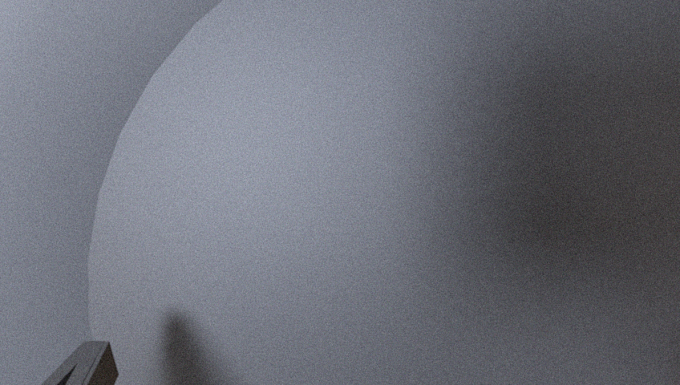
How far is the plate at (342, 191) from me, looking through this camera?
9.9 cm
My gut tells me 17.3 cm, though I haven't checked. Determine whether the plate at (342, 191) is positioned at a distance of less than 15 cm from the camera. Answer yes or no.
Yes
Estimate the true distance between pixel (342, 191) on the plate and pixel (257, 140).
1.8 cm
